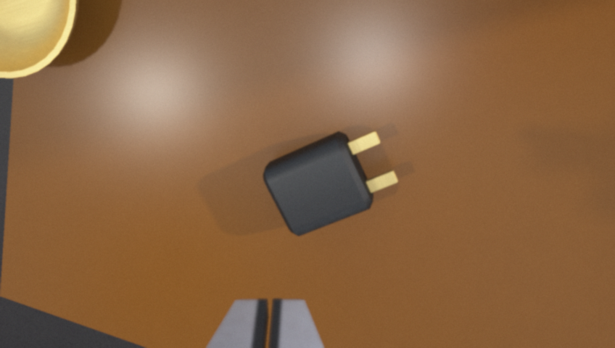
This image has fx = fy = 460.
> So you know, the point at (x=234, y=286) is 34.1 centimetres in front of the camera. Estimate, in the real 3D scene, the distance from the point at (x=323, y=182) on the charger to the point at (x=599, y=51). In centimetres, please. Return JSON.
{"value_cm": 17}
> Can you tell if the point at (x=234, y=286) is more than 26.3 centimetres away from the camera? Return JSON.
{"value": true}
